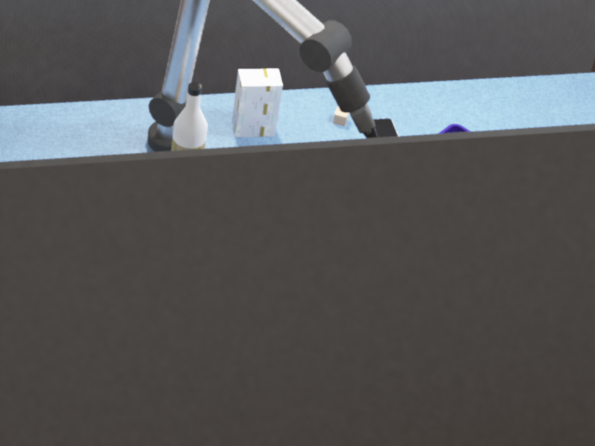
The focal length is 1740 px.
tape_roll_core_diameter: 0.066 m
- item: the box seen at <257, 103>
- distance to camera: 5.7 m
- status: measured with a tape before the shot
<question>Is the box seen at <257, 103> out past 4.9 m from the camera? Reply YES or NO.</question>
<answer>YES</answer>
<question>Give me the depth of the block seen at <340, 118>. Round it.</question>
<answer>The block seen at <340, 118> sits 5.9 m from the camera.</answer>
